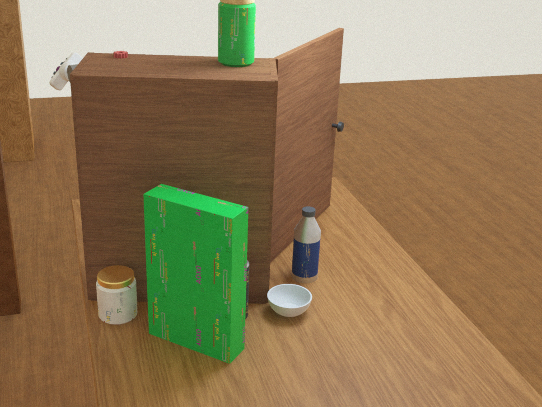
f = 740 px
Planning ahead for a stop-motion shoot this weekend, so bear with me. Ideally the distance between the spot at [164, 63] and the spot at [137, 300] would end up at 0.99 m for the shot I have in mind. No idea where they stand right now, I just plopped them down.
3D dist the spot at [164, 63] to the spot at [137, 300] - 0.51 m.
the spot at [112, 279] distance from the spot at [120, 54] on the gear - 0.46 m.
